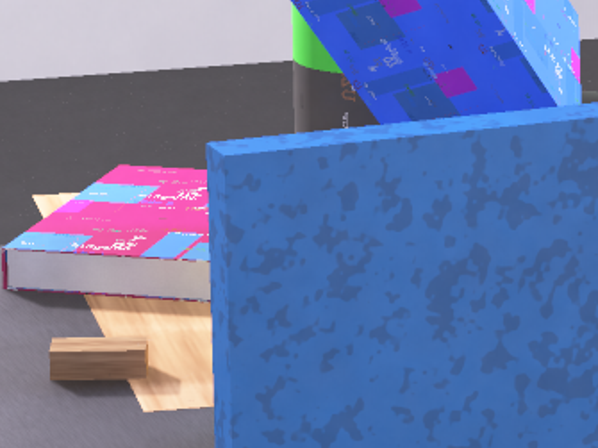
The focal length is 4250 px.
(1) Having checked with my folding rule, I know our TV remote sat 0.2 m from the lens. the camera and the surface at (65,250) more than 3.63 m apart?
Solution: No.
